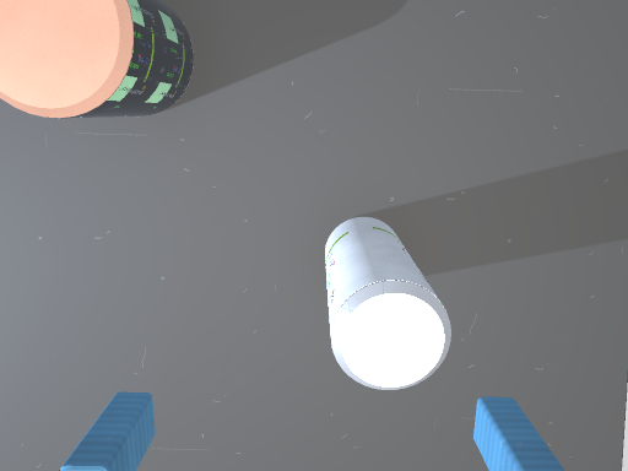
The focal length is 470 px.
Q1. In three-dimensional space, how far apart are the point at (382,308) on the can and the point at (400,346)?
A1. The straight-line distance between the point at (382,308) on the can and the point at (400,346) is 2 centimetres.

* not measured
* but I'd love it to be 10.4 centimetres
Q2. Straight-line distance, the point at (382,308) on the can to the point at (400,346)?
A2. Measured point to point, the point at (382,308) on the can and the point at (400,346) are 2 centimetres apart.

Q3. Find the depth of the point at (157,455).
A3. The range from the camera to the point at (157,455) is 37.6 centimetres.

